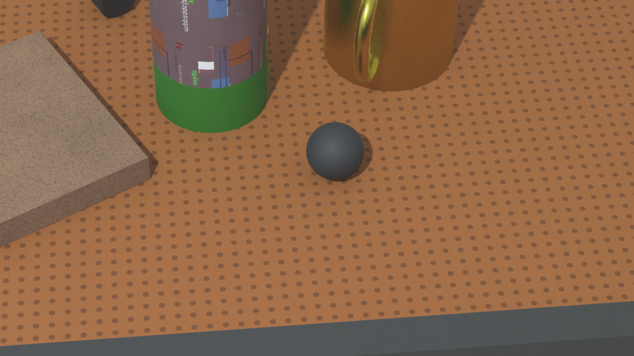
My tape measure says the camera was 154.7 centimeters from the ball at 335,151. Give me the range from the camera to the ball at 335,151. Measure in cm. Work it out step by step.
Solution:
Distance = 154.7 cm (as stated)
So the depth is 154.7 cm.
